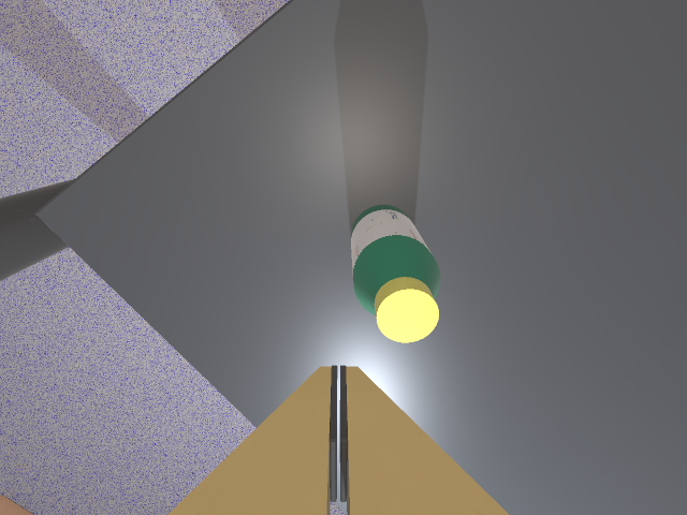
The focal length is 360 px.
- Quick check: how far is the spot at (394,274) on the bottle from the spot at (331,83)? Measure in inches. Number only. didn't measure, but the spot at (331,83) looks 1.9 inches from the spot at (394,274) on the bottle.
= 5.6
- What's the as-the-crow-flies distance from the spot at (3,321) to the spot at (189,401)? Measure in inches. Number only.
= 23.8
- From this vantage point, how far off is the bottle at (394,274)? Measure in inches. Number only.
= 7.1
